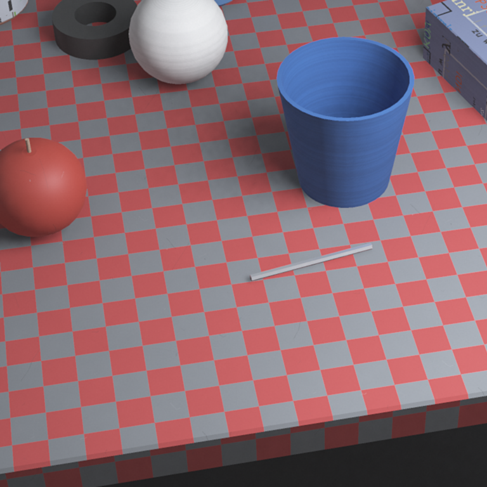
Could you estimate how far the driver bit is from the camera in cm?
Approximately 93.2 cm.
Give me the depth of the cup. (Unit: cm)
Approximately 98.9 cm.
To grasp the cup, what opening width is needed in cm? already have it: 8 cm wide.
8 cm.
